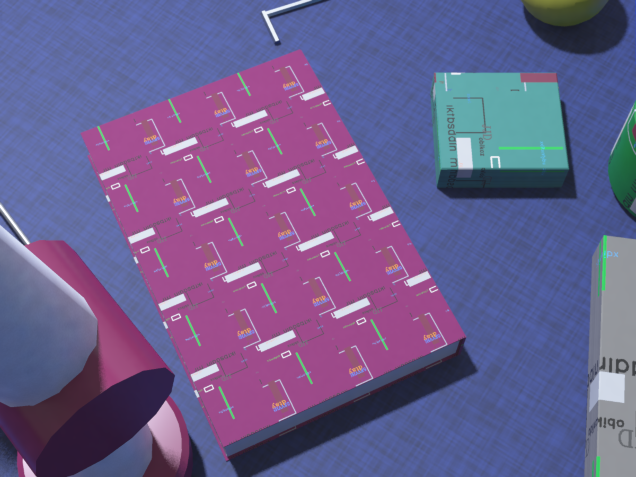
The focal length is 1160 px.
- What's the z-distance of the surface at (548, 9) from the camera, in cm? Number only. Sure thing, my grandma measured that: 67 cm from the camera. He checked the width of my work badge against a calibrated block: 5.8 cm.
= 67
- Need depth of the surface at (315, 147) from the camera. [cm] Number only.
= 63
